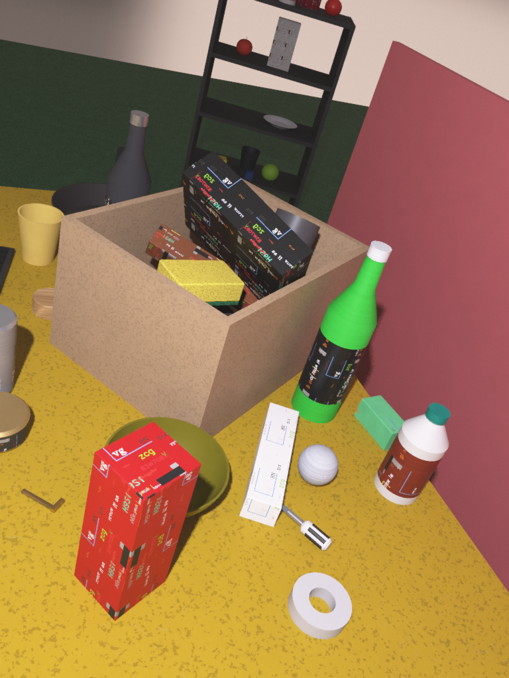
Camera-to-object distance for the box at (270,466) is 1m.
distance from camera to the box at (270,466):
1m
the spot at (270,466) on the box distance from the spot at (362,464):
0.214m
